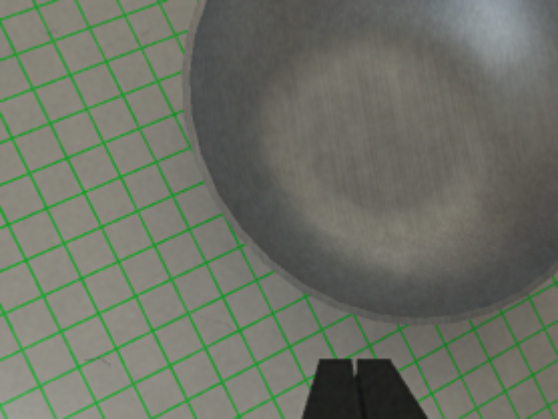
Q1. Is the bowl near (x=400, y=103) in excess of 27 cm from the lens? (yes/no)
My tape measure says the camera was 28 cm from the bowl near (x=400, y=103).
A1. yes

